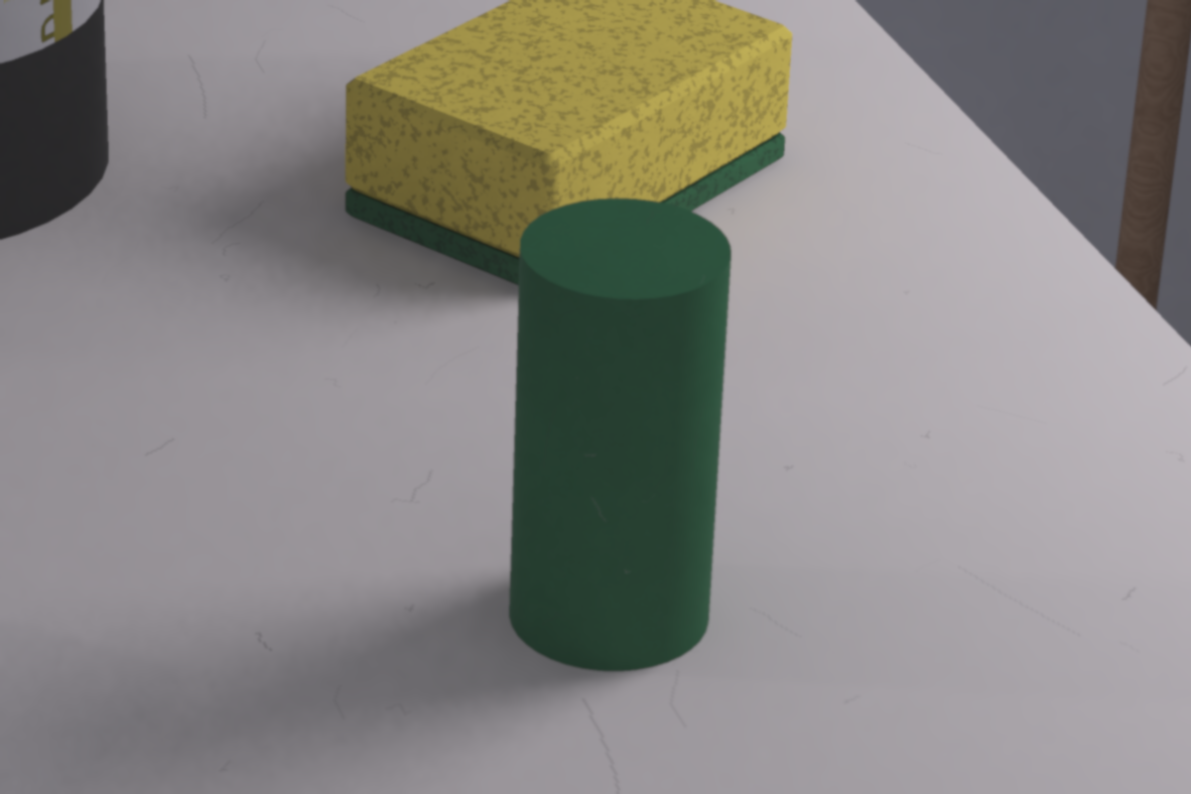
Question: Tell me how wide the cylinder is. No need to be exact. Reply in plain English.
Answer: The span of the cylinder from edge to edge is 0.04 meters.

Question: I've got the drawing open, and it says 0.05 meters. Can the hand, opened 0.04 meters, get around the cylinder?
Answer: No.

